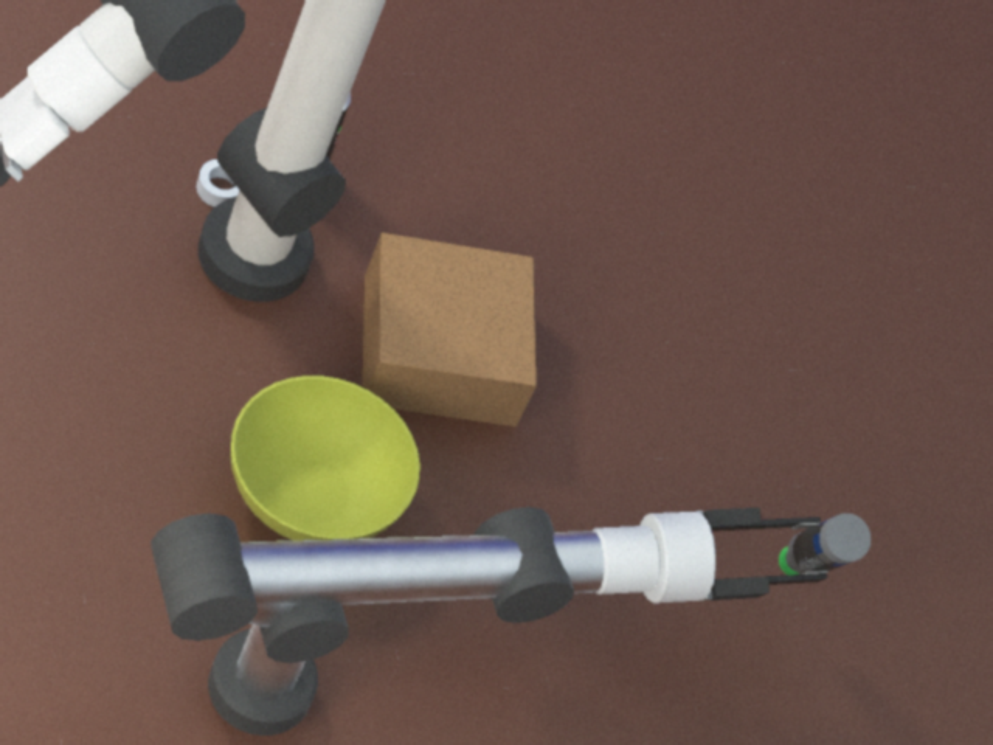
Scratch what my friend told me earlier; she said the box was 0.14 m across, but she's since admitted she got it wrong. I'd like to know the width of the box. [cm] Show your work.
Depth ≈ 272.1 cm
Endpoints: (365, 317), (534, 342)
Apparent span = sqrt((534 - 365)^2 + (342 - 317)^2) = 171 px
Focal length ≈ 2680 px
Physical span = depth * apparent span / focal length = 272.1 * 171 / 2680 = 17.4 cm
